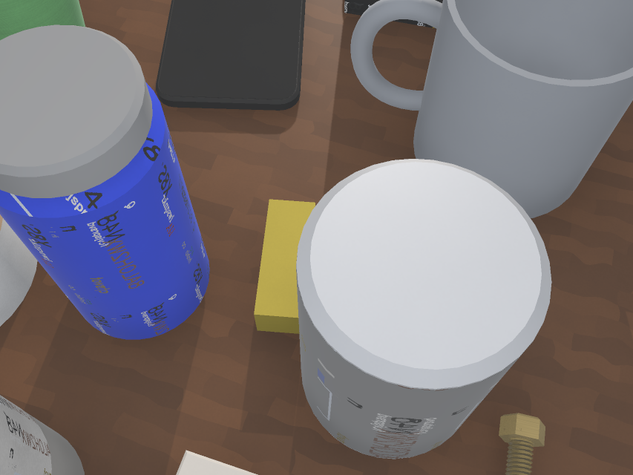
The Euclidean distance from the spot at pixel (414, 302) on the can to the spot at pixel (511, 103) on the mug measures 4.3 inches.
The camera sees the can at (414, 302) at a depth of 7.3 inches.
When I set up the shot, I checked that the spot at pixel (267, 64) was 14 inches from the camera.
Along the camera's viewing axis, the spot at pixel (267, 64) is 14 inches out.
